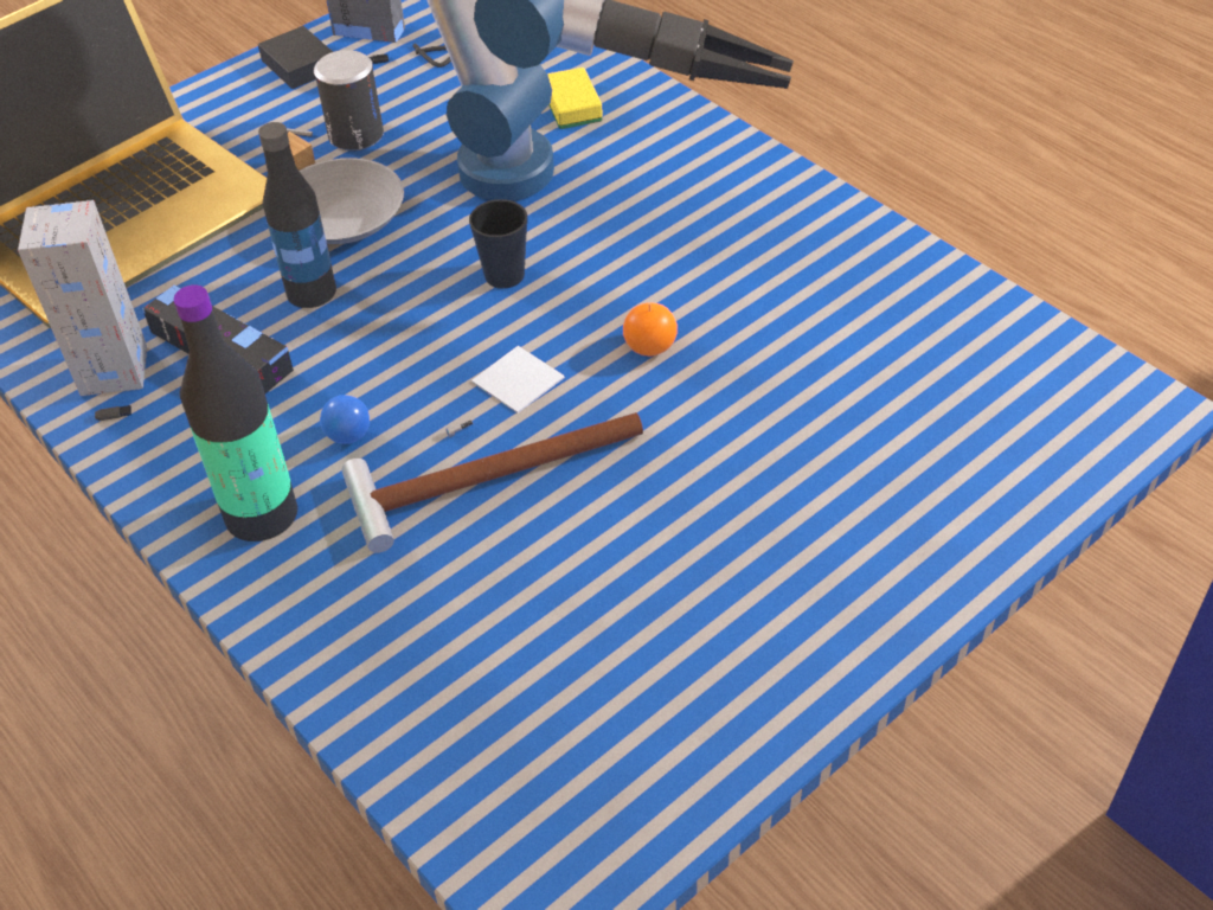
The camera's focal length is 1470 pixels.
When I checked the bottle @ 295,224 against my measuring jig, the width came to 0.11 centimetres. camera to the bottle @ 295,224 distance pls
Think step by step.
0.11 centimetres can't be right, so I'll go by the picture.
True size ≈ 5.8 cm
Opposite edges: (266, 221), (317, 208)
Size in pixels = √((317 - 266)² + (221 - 208)²) = 53 px
Depth = focal length × true size / size in pixels = 1470 × 5.8 / 53 = 160.9 cm
